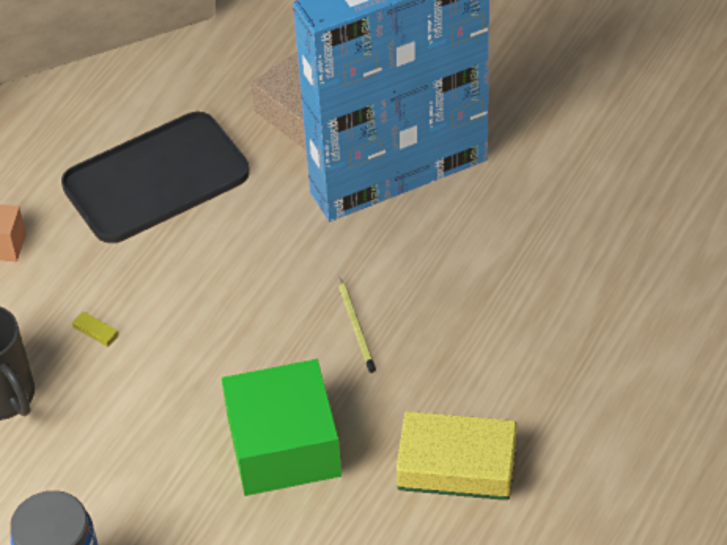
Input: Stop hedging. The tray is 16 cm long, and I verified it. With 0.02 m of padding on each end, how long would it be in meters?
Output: 0.2 m.
